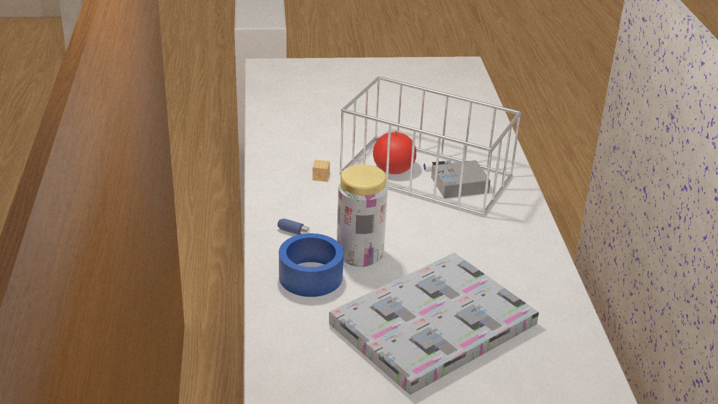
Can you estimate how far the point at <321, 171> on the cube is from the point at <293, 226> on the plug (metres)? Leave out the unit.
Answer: 0.17
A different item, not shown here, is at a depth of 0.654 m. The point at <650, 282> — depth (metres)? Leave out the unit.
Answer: 2.1
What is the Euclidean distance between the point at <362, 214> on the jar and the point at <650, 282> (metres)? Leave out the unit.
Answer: 0.86
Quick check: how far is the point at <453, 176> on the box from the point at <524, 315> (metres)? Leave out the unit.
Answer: 0.38
